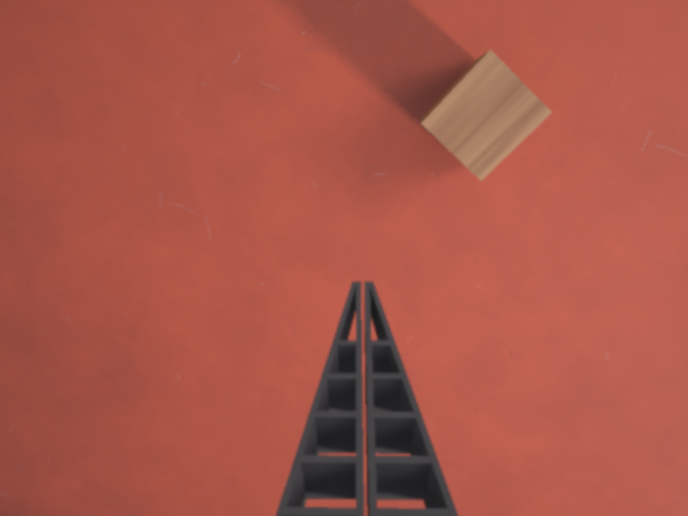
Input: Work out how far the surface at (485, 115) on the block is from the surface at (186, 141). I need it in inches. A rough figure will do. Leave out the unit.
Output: 7
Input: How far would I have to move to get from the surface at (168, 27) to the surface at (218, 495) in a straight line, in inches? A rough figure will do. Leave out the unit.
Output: 14
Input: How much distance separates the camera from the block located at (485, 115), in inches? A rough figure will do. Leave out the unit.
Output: 9
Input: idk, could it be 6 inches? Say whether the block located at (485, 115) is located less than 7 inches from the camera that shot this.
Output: no
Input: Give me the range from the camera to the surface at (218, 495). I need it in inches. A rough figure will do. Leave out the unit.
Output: 16
